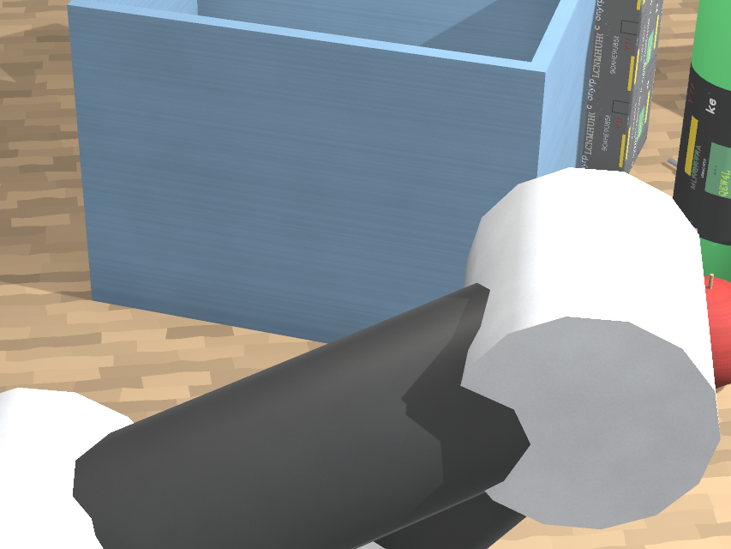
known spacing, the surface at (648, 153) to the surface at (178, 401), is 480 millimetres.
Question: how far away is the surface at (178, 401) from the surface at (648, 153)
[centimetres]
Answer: 48 cm

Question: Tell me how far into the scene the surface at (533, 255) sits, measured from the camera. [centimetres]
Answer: 71.5 cm

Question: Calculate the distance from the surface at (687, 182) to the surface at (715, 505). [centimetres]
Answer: 26.2 cm

